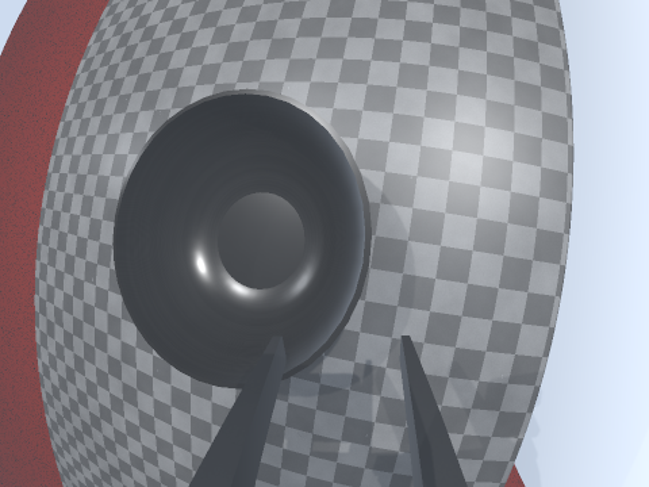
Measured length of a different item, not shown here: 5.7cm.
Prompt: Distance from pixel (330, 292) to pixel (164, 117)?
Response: 20.9cm.

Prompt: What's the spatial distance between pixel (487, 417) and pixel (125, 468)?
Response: 35.9cm.

